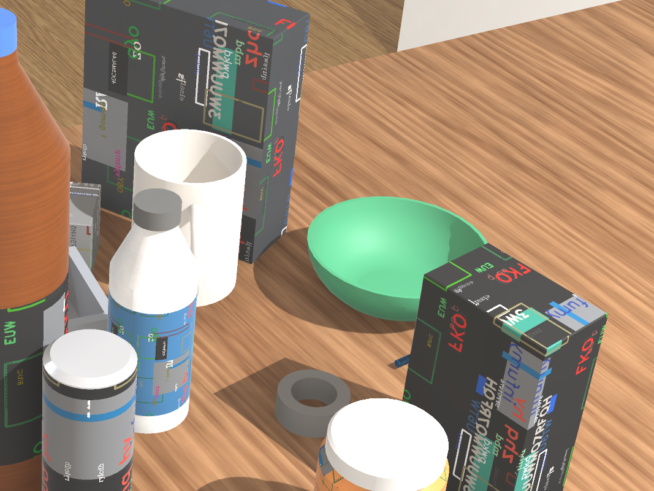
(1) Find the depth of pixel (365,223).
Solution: 118.5 centimeters.
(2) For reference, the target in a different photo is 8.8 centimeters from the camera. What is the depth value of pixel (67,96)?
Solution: 295.4 centimeters.
